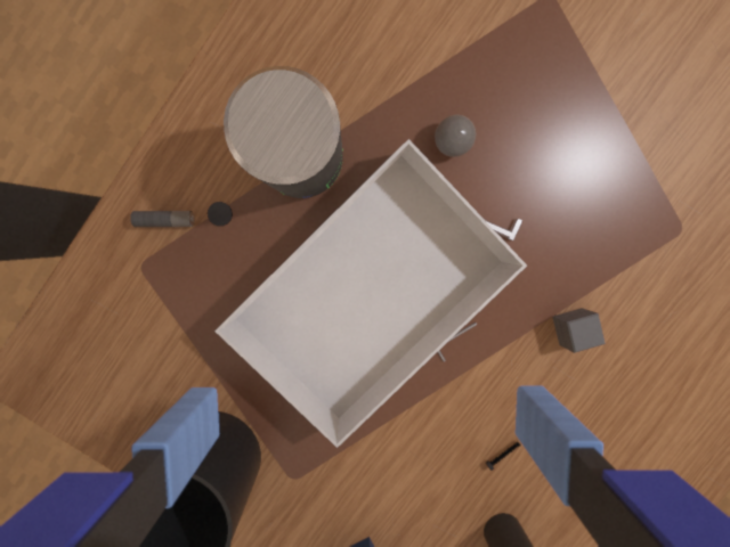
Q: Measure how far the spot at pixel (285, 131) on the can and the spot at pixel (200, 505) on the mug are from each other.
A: Approximately 0.348 m.
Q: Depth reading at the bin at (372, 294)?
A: Close to 0.382 m.
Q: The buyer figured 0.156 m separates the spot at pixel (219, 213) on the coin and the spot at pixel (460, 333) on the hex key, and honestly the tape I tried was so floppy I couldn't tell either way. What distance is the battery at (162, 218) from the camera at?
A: 0.359 m.
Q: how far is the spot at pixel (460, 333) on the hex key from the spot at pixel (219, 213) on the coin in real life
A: It comes to 0.246 m.
